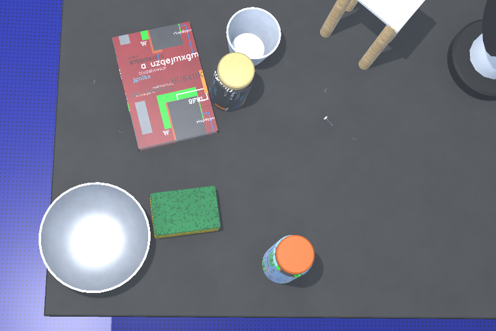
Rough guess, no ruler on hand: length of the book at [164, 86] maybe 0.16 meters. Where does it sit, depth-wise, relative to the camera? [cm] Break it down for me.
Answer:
Real span ≈ 19.3 cm
Opposite edges: (151, 29), (178, 141)
Span in pixels = √((178 − 151)² + (141 − 29)²) = 115 px
Focal length ≈ 920 px
Depth = focal length × real span / span in pixels = 920 × 19.3 / 115 = 154.4 cm
